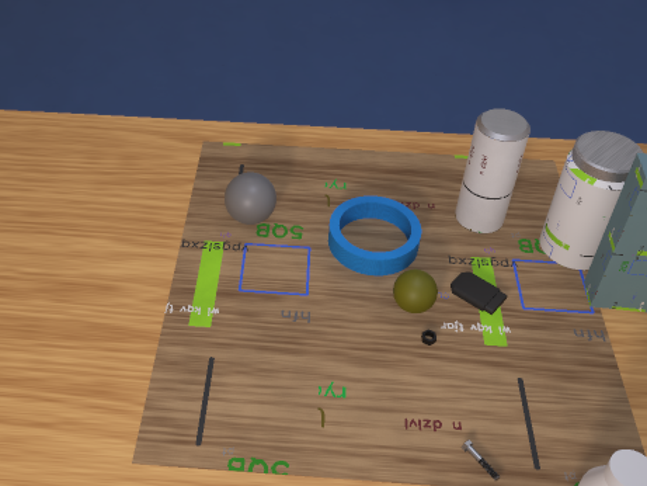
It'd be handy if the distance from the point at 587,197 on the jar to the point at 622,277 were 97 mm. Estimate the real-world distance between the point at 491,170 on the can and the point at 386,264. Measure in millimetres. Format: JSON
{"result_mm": 142}
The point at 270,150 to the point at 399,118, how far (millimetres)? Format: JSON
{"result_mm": 1596}
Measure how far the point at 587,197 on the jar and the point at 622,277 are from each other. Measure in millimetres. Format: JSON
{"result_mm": 83}
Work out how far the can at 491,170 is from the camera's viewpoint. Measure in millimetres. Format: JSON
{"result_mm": 805}
